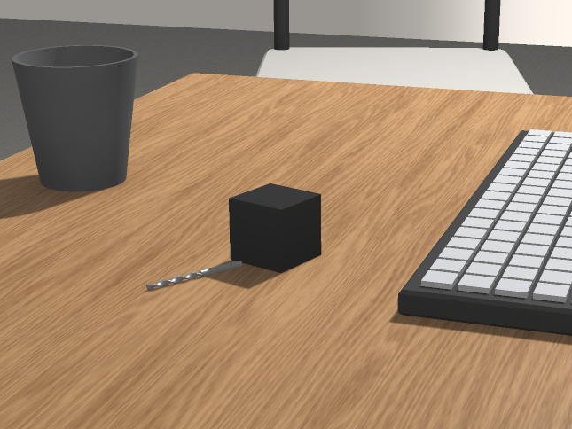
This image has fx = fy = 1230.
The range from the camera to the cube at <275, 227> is 26.7 inches.
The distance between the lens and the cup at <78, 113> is 32.1 inches.
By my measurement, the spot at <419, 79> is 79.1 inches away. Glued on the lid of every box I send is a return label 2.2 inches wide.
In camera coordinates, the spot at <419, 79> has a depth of 79.1 inches.
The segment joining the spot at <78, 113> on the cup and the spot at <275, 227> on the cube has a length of 8.2 inches.
